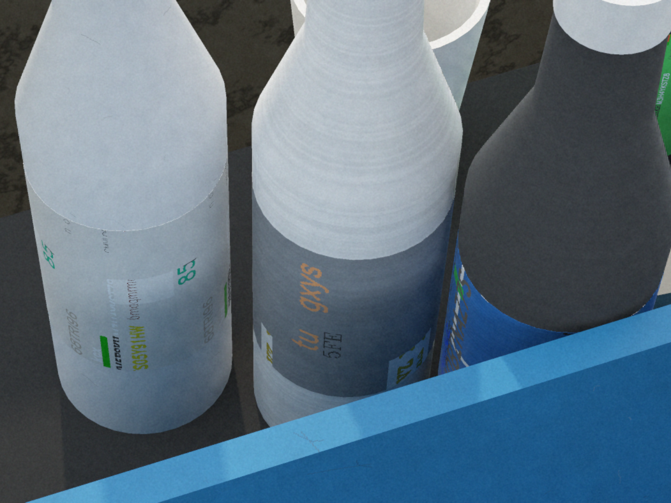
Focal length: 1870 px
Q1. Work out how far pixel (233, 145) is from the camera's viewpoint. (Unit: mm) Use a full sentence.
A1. The z-distance from the camera to pixel (233, 145) is 1136 mm.

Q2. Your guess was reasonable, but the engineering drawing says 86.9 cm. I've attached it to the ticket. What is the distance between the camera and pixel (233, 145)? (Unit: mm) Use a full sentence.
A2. Measured from the camera, pixel (233, 145) is 869 mm away.

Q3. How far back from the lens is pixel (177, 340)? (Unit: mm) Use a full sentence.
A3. The distance between the lens and pixel (177, 340) is 451 mm.

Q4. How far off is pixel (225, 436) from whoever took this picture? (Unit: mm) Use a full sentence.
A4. Pixel (225, 436) sits 483 mm from the camera.

